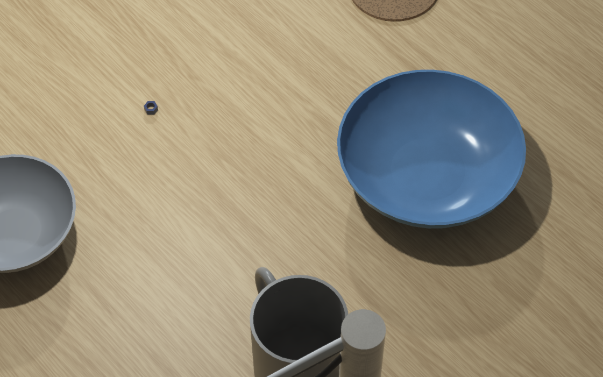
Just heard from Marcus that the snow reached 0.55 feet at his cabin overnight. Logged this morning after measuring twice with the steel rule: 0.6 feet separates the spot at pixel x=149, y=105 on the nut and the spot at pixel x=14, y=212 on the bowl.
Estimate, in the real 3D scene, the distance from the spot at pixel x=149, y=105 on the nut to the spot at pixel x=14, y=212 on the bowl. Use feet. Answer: 0.6
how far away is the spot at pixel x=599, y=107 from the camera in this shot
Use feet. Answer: 4.6
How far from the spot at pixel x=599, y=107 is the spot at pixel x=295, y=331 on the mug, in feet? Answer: 1.4
